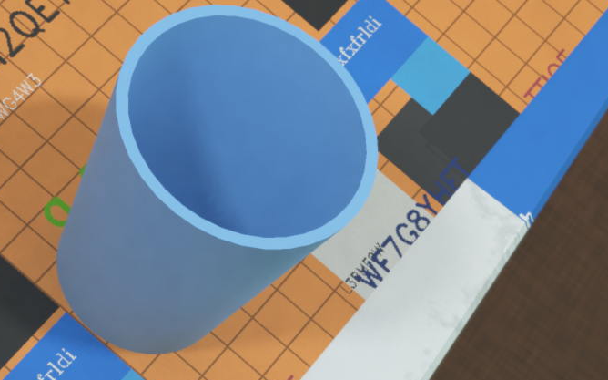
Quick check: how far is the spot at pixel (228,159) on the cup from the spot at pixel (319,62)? ~0.047 m.
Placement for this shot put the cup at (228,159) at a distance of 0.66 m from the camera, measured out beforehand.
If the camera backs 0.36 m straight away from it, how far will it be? 1.02 m.
